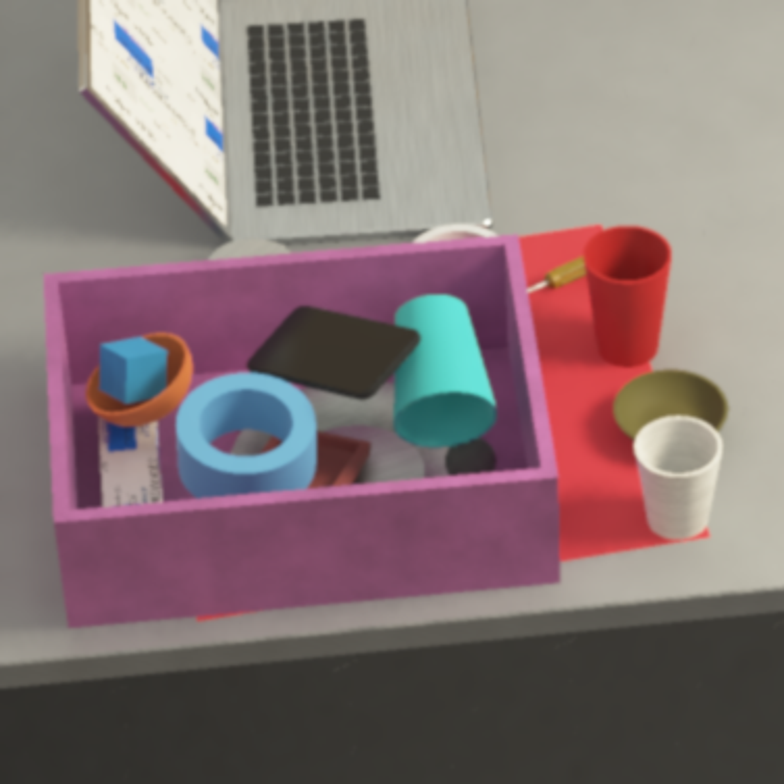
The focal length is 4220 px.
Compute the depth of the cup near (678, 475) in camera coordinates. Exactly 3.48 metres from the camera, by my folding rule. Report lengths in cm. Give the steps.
Distance from the camera ≈ 348.0 cm (from the question)
There's nothing to calculate: the depth is 348.0 cm.
